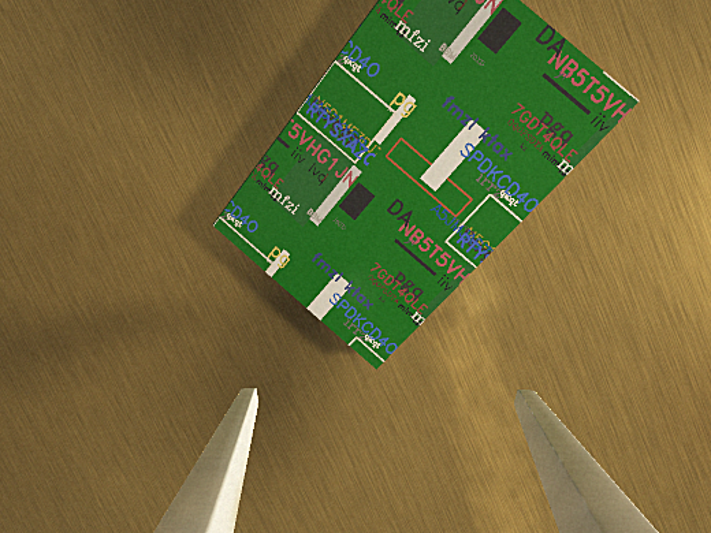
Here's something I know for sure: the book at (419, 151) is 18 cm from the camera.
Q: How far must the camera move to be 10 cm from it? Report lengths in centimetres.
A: 8
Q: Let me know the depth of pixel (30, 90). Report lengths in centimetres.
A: 21.4
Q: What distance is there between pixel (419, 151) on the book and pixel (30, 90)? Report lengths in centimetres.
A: 20.1
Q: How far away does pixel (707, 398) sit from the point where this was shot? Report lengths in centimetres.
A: 19.7
